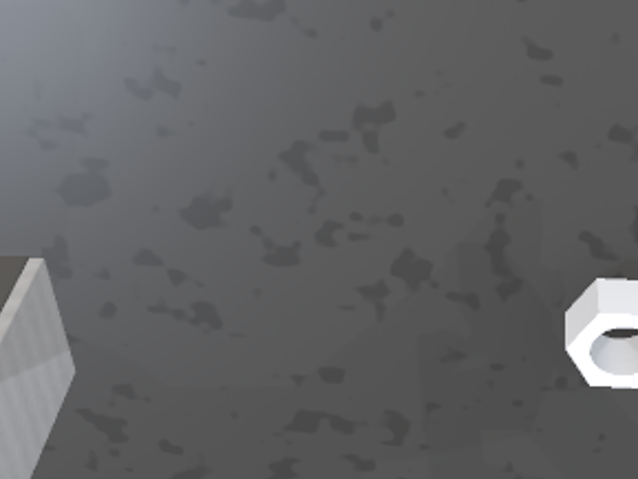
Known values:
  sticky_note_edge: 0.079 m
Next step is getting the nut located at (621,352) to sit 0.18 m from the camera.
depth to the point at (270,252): 0.245 m
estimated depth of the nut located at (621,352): 0.244 m
